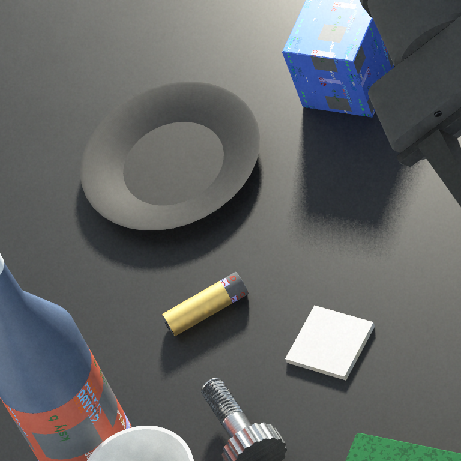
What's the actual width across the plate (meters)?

0.16 m

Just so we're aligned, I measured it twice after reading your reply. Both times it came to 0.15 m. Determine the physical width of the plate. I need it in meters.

0.15 m

